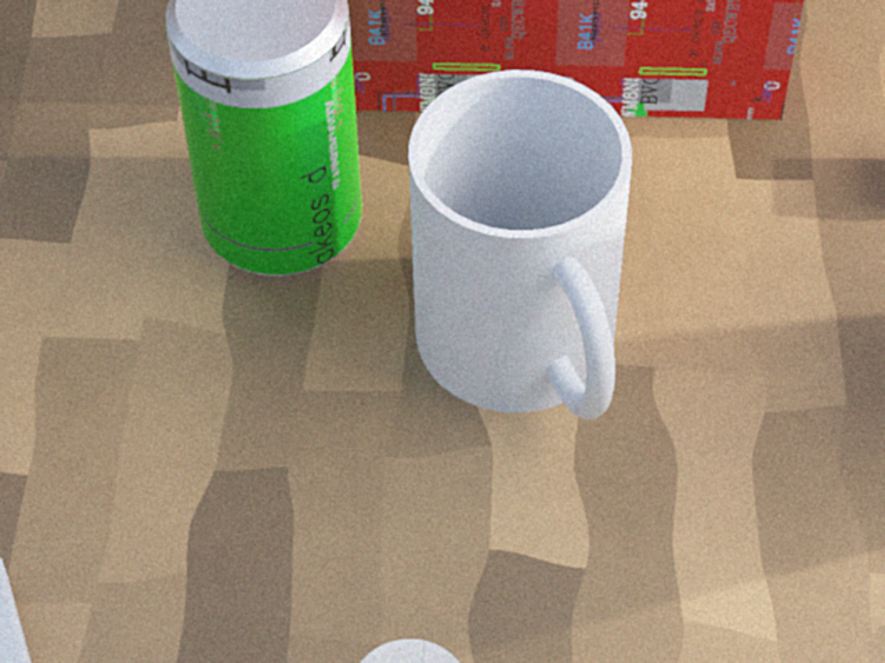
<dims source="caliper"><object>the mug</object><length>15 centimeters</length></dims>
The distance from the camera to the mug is 79.5 centimeters.
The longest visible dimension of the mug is 15 centimeters.
